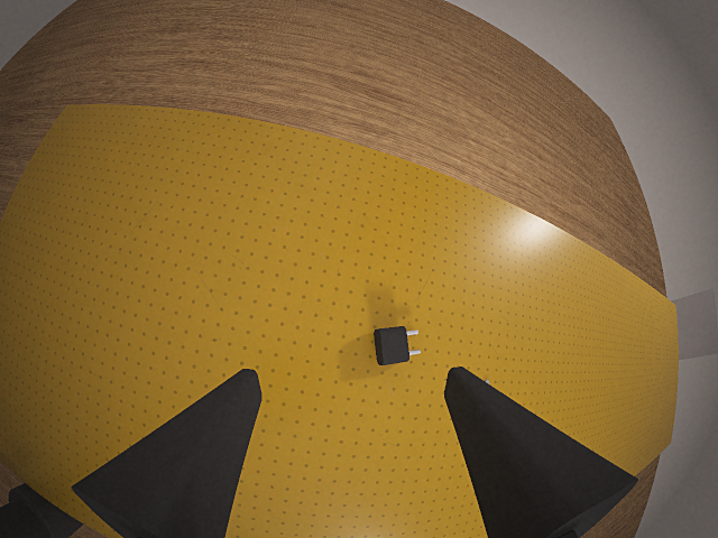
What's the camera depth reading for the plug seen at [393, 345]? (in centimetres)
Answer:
24.4
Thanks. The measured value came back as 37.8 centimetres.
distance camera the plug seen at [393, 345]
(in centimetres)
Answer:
37.8
